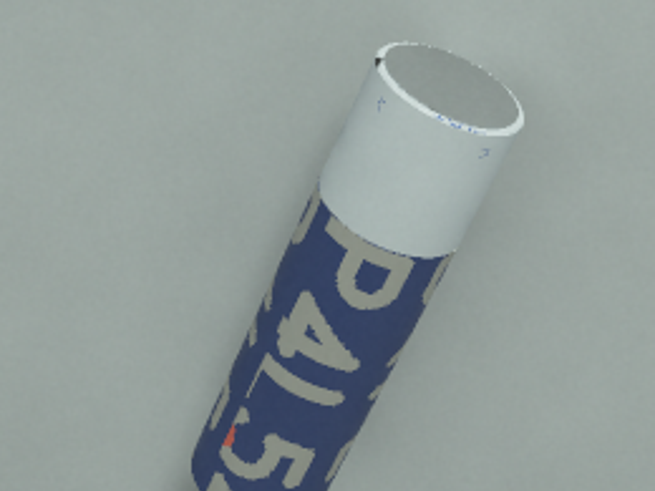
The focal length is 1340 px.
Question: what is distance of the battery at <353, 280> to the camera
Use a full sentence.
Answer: Along the camera's viewing axis, the battery at <353, 280> is 12 cm out.

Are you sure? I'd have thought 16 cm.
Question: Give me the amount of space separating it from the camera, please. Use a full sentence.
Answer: The camera depth at the battery at <353, 280> is 12 cm.

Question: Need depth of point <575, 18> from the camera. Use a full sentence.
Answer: The camera depth at point <575, 18> is 11.8 cm.

